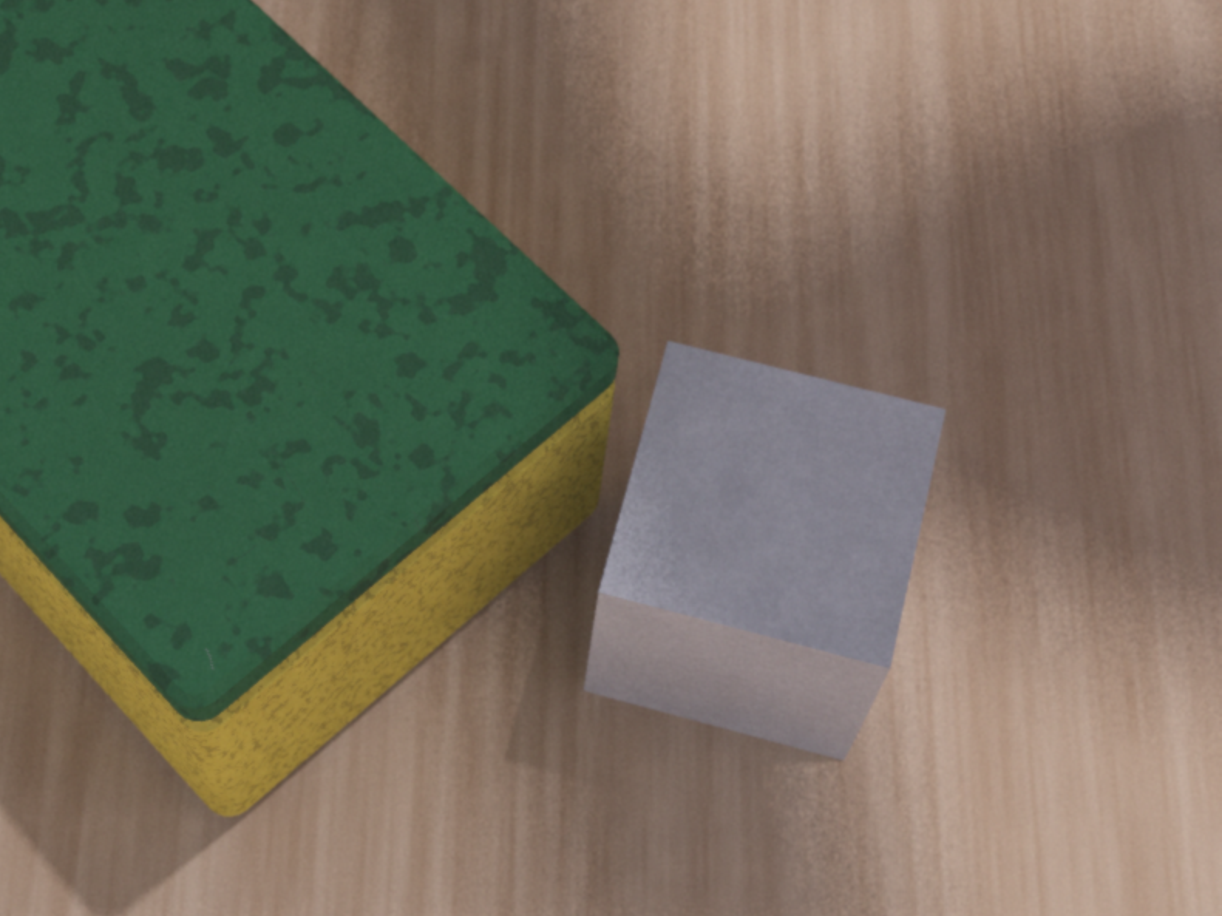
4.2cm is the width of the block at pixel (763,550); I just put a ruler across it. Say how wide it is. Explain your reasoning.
Real size = 4.2 cm (your figure)
No estimate is needed, so the answer is 4.2 cm.
